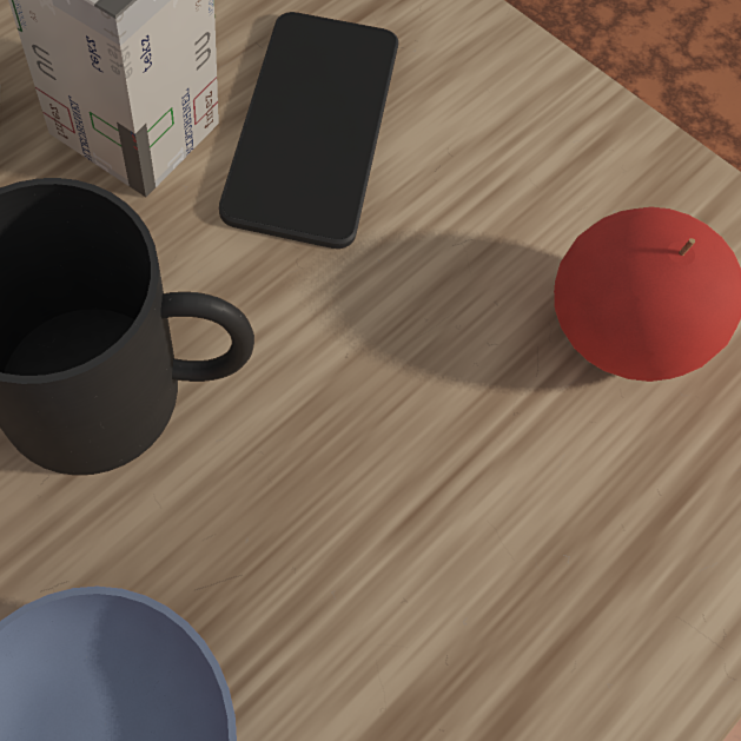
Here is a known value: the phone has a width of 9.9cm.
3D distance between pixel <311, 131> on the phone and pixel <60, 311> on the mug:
23cm
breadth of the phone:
9.9cm
